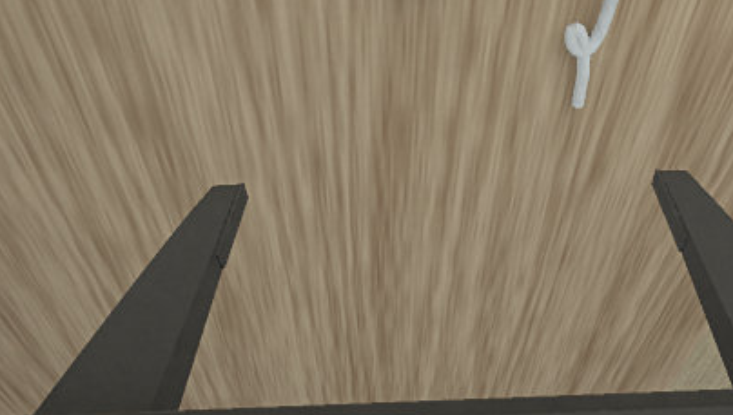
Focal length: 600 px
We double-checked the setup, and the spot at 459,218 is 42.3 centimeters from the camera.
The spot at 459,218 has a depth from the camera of 42.3 centimeters.
